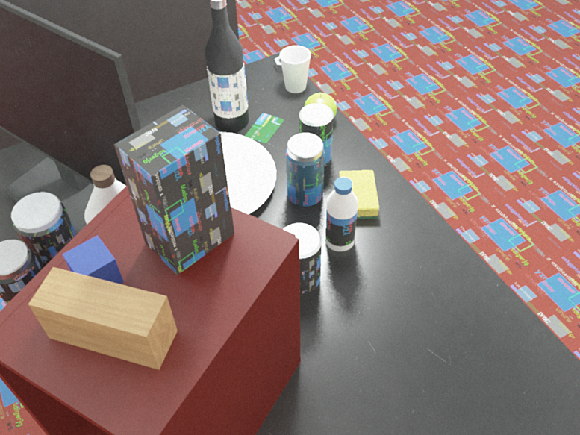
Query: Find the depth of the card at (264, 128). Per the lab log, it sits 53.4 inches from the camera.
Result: 53.4 inches
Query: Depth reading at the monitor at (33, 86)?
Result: around 40.2 inches
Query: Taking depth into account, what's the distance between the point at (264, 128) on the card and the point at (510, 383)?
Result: around 28.1 inches
